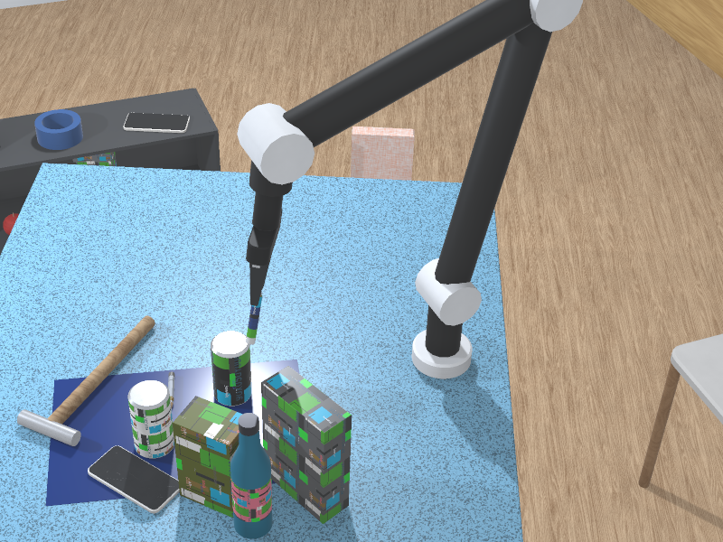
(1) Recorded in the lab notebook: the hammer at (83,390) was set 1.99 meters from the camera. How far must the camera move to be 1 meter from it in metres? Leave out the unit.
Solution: 0.99
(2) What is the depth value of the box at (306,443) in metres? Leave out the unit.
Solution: 1.73
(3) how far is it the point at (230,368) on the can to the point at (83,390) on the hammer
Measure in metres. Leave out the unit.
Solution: 0.27
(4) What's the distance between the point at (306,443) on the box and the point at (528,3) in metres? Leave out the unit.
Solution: 0.72
